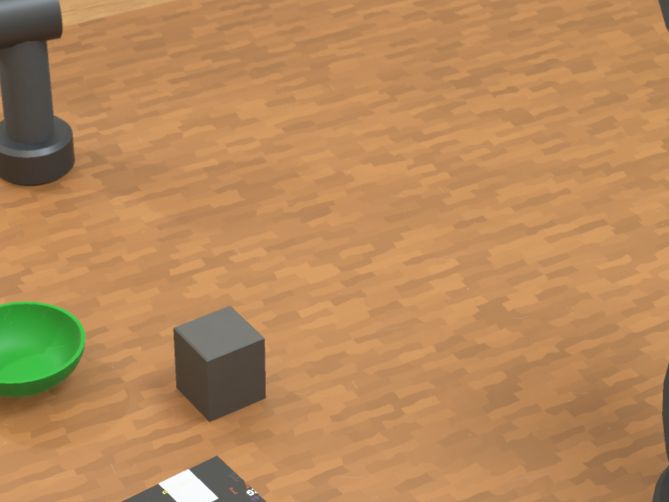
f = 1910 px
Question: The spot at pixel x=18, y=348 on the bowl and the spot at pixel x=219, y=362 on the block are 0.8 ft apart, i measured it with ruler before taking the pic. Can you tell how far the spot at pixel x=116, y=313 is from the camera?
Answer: around 6.7 ft

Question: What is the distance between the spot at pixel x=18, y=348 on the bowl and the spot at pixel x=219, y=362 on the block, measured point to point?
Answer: 0.8 ft

